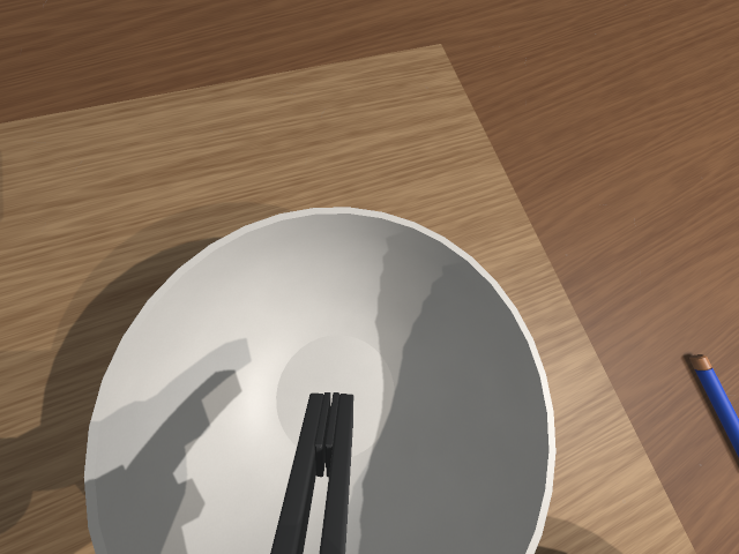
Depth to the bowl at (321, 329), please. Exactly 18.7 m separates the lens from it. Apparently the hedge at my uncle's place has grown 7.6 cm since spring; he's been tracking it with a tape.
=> About 18.7 cm, going by the photo. Is 18.7 m a typo?
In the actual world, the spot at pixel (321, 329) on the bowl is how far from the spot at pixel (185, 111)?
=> 17.5 cm
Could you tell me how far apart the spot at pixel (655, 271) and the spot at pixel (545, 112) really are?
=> 15.3 cm
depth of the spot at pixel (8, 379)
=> 16.3 cm
